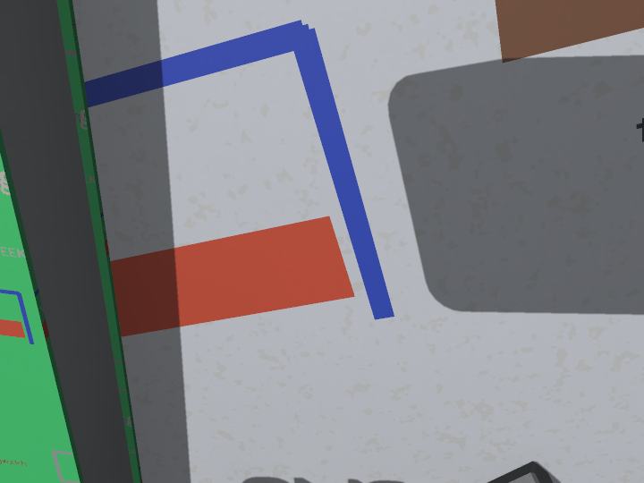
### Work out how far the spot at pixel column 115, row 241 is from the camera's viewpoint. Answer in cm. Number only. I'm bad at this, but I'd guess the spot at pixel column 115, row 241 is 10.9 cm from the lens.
9

